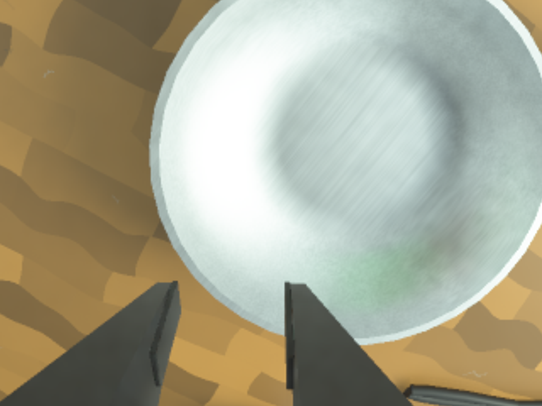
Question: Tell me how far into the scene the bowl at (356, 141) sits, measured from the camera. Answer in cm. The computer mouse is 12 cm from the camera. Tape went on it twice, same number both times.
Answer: 17.1

